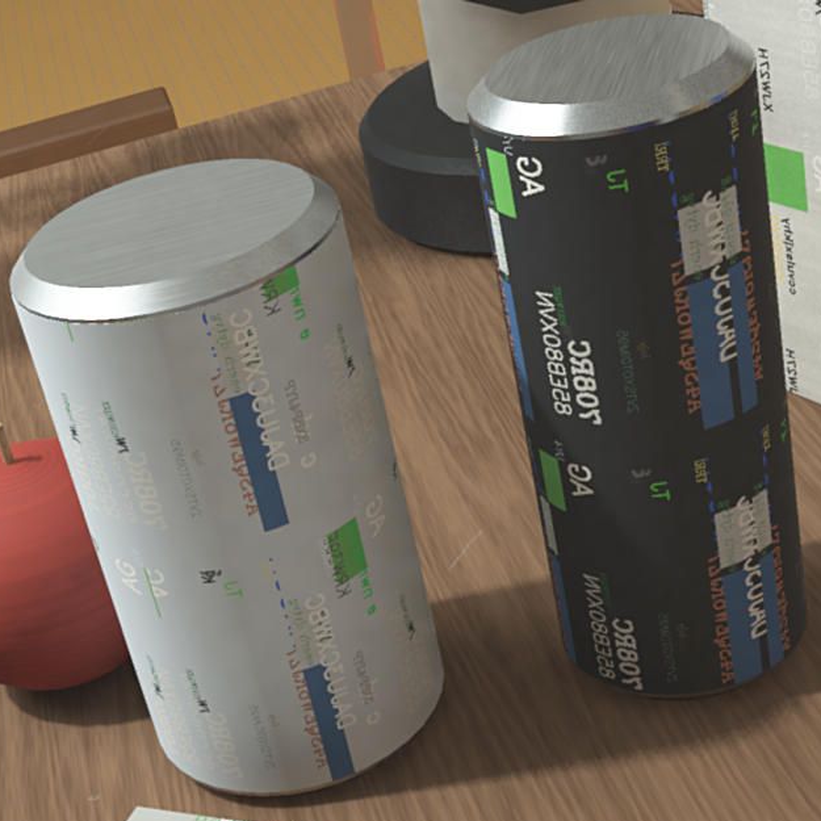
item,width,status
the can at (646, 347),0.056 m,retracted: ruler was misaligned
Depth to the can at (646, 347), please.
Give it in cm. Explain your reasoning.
Actual size: about 5.1 cm
Endpoints: (514, 371), (782, 346)
Apparent size = sqrt((782 - 514)^2 + (371 - 346)^2) = 269 px
Focal length: about 1810 px
Depth = focal length * actual size / apparent size = 1810 * 5.1 / 269 = 34.3 cm
